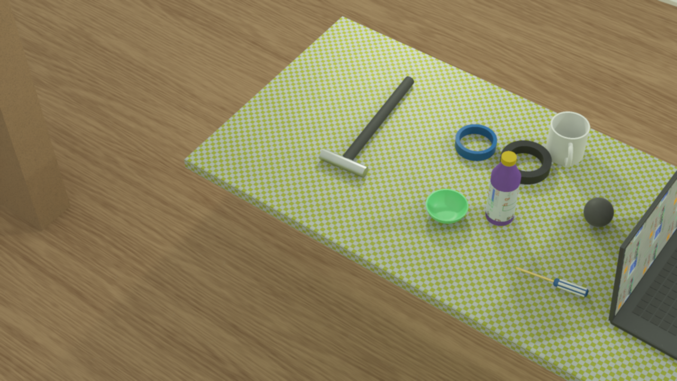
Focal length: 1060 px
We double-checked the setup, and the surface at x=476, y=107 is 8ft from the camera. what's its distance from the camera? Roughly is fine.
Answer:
The range from the camera to the surface at x=476, y=107 is 8ft.
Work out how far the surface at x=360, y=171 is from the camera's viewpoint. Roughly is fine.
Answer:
The scene depth at the surface at x=360, y=171 is 7ft.
